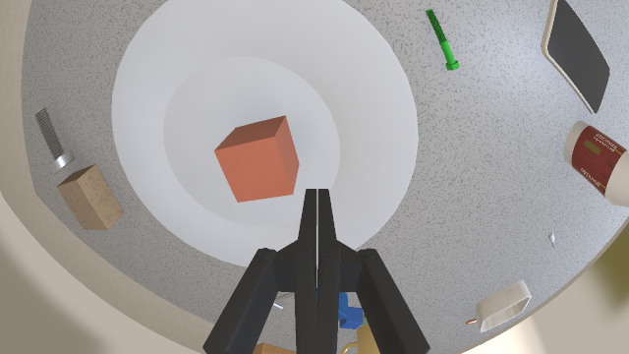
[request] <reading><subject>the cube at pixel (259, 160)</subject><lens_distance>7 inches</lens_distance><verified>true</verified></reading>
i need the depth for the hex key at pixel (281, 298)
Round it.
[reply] roughly 15 inches
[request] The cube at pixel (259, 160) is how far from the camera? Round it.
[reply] 7 inches
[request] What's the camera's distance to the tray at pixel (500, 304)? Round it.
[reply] roughly 15 inches
